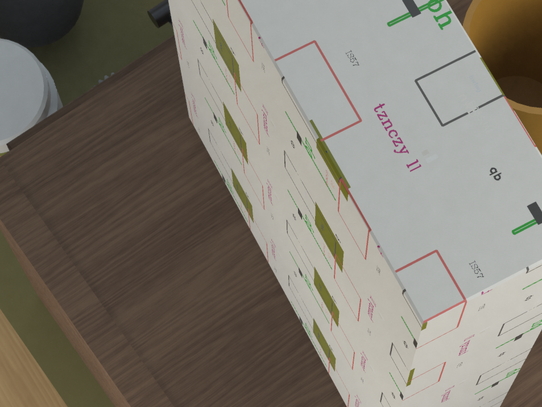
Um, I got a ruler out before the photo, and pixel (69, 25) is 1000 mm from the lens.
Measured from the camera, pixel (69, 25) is 1000 mm away.
